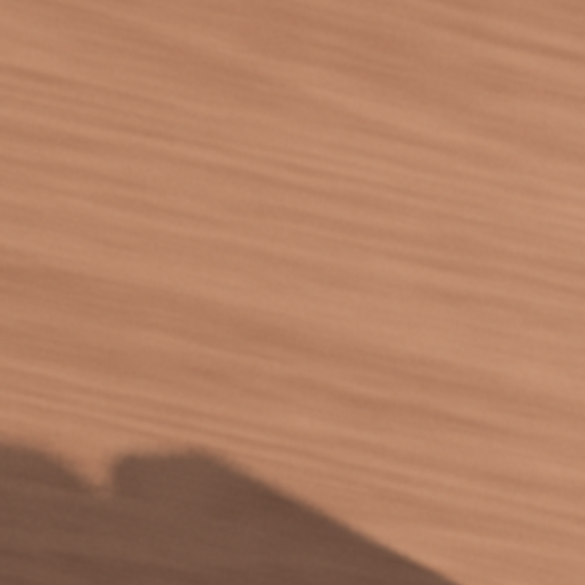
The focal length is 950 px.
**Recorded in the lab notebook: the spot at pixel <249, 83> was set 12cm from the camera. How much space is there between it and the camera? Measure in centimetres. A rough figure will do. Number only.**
12

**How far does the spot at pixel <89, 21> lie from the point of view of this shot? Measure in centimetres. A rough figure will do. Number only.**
12

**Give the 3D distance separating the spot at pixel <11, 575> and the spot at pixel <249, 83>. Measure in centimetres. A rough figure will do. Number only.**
8

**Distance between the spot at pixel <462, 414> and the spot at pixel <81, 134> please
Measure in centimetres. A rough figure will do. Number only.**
6

